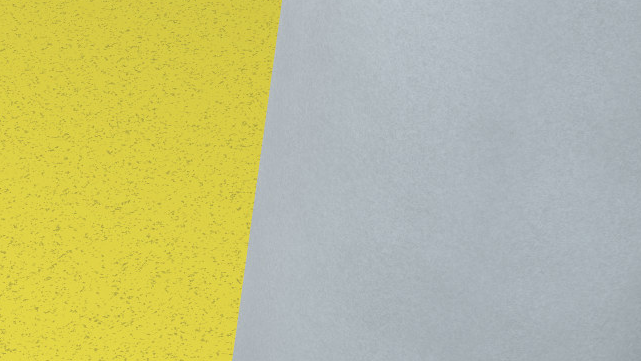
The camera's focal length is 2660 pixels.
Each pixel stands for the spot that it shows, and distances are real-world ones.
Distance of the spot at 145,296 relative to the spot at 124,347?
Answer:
0.03 meters
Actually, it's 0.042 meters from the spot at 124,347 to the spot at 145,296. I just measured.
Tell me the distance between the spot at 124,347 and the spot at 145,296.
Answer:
Straight line: 0.042 meters.
